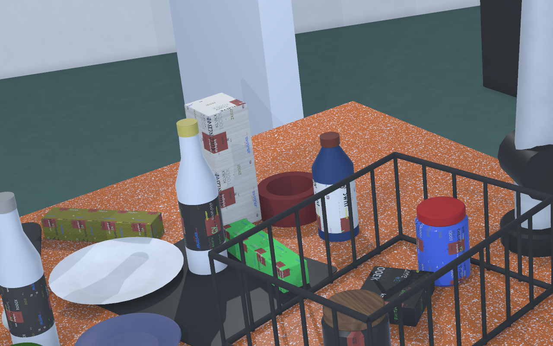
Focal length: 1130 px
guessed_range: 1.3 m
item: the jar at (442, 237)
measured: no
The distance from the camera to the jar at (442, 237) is 1.5 m.
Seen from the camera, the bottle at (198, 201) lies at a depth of 1.6 m.
